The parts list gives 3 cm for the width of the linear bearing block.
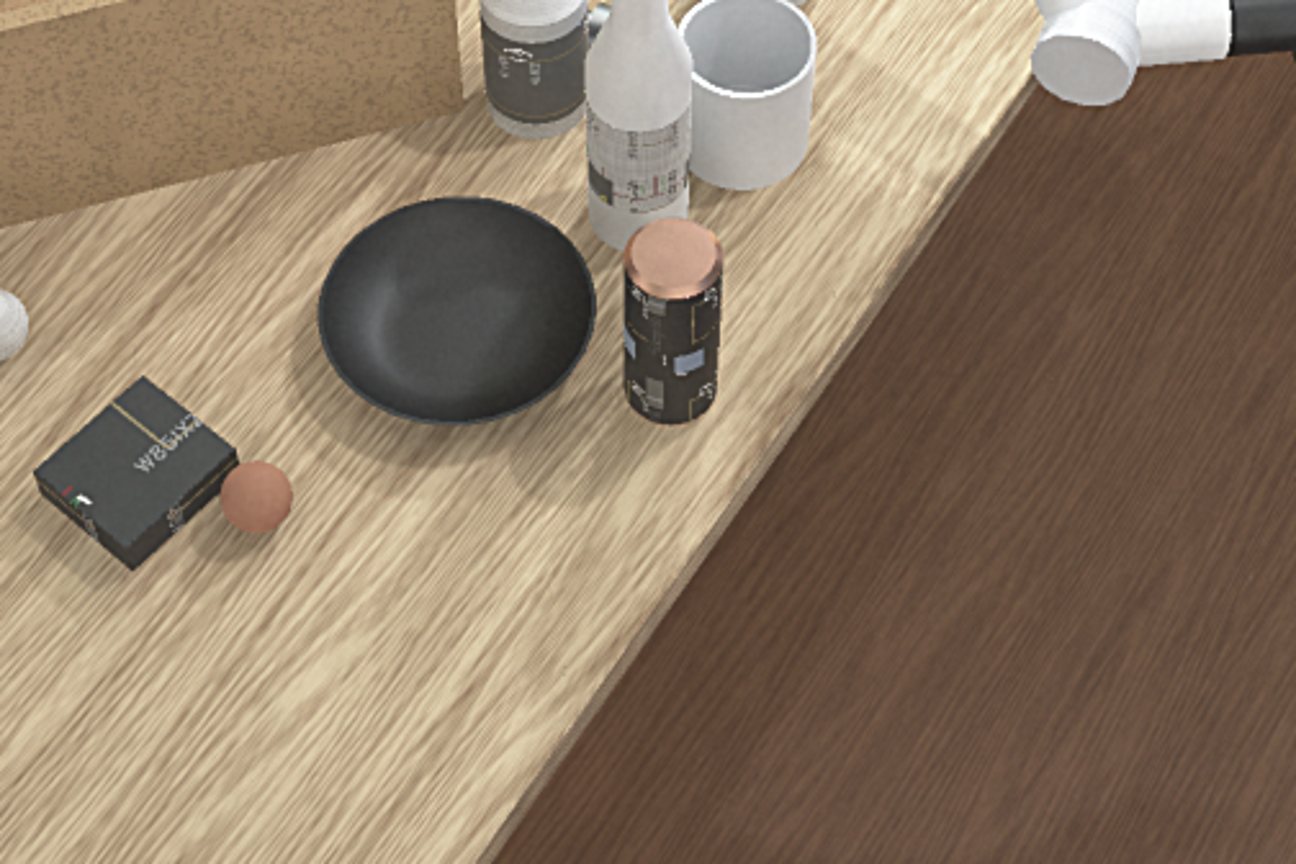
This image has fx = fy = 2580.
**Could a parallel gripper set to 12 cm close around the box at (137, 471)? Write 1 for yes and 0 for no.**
1

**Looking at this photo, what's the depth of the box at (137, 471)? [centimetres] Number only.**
142

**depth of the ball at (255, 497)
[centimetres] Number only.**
140

